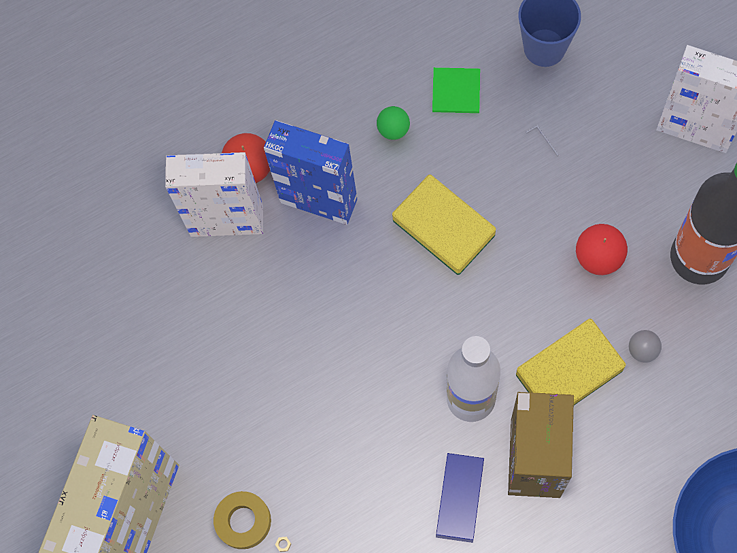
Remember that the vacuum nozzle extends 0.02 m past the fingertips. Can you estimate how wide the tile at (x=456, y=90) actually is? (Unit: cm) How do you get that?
Distance from the camera ≈ 182.2 cm
Edge pixels: (433, 89), (479, 90)
Size in pixels = √((479 − 433)² + (90 − 89)²) = 46 px
Focal length ≈ 1400 px
Real size = distance from the camera × size in pixels ÷ focal length = 182.2 × 46 ÷ 1400 = 6.0 cm
